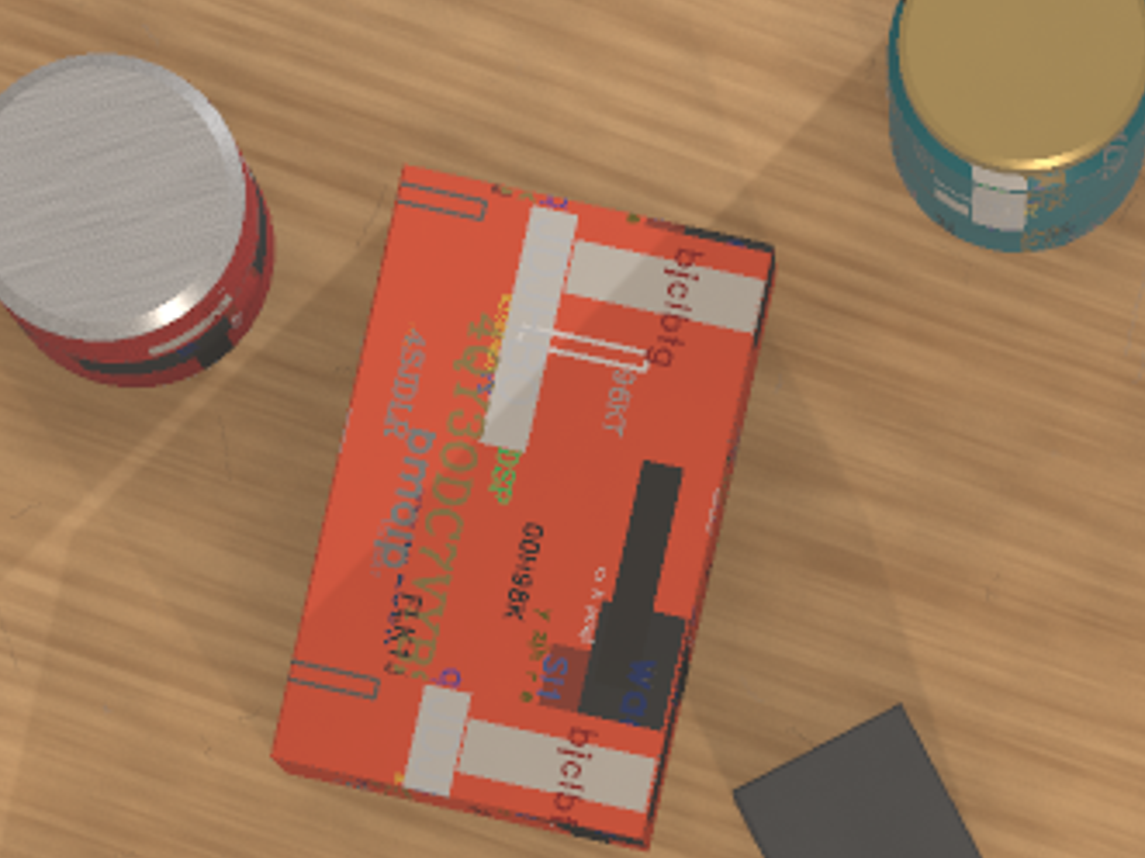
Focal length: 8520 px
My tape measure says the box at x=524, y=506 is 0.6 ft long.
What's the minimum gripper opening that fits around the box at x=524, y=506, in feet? 0.4 ft
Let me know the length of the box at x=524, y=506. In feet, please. 0.6 ft
